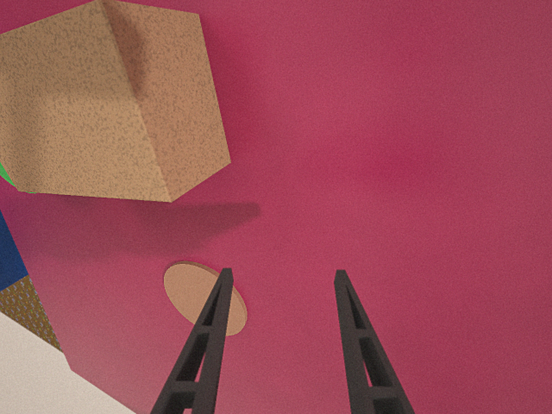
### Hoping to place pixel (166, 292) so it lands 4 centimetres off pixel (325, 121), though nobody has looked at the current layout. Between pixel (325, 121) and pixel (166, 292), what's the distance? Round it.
Around 23 centimetres.

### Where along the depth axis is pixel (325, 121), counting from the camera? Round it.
13 centimetres or so.

